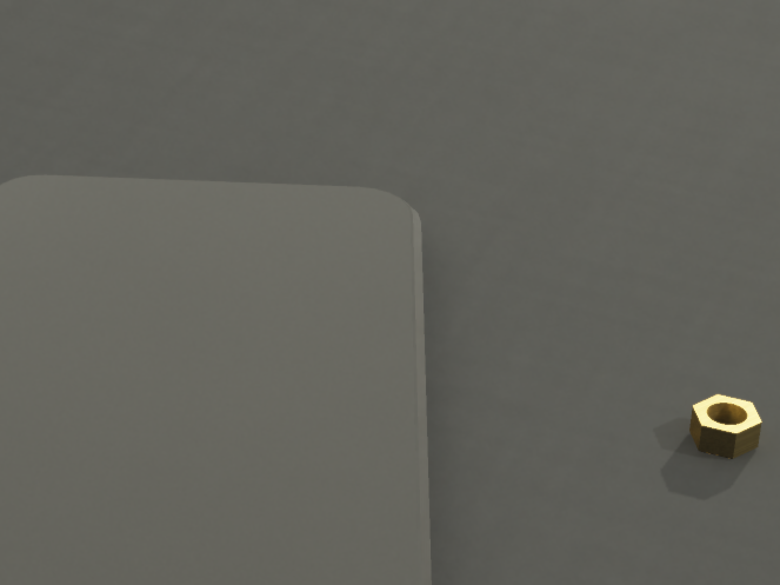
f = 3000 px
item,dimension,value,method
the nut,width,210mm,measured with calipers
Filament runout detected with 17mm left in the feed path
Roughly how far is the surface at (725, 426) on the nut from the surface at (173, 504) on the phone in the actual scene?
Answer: Approximately 91mm.
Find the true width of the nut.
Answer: 210mm can't be right. It looks like about 11mm.
